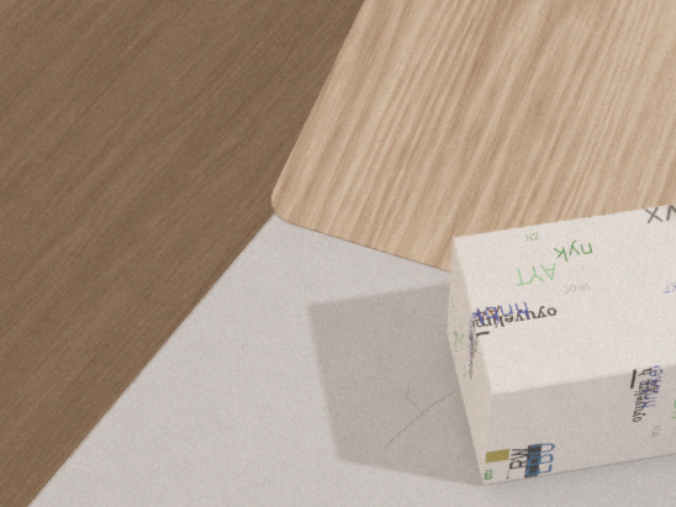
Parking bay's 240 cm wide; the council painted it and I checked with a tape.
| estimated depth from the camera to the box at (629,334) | 85 cm. |
